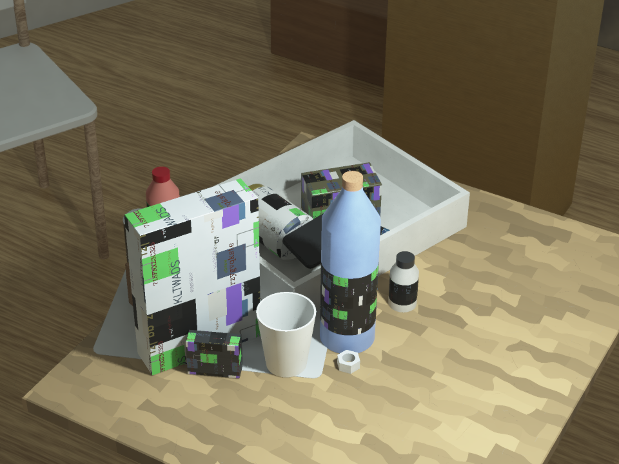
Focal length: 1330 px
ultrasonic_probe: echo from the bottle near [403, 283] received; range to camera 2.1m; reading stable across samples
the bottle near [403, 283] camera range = 2.1m
